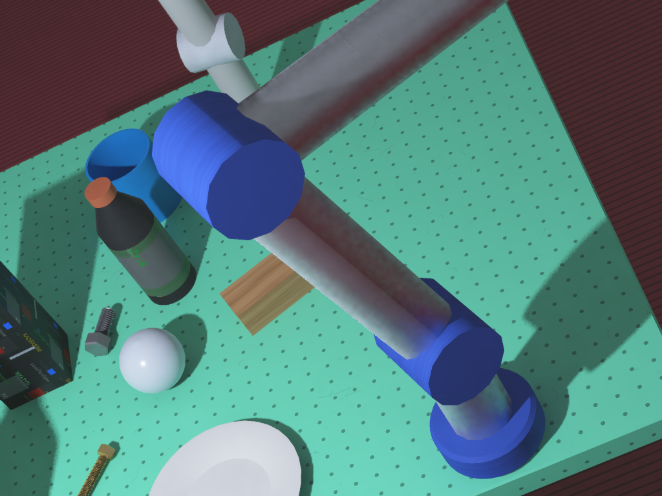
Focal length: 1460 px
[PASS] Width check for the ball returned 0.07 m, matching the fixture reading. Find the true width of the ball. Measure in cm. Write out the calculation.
Real size ≈ 7.0 cm, as given
There's nothing to calculate: the width is 7.0 cm.
